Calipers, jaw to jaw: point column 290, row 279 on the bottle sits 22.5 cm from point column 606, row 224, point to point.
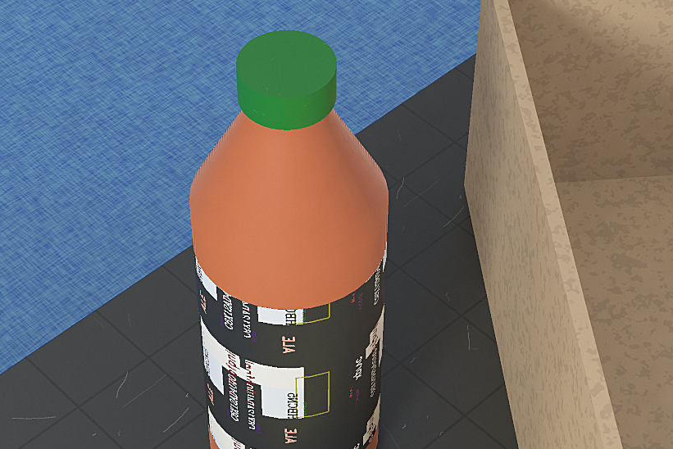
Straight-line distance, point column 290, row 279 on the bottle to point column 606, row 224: 22.5 cm.
